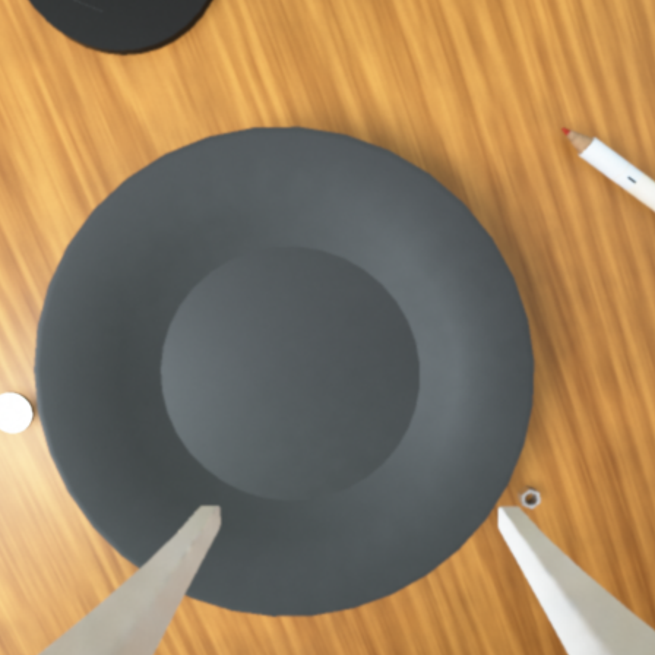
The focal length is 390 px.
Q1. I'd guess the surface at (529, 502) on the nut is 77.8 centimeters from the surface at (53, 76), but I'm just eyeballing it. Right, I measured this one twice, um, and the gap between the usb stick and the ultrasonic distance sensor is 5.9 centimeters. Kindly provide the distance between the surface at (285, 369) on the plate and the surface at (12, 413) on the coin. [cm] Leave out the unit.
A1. 14.7

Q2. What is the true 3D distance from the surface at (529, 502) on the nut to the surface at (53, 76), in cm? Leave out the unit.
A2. 32.8

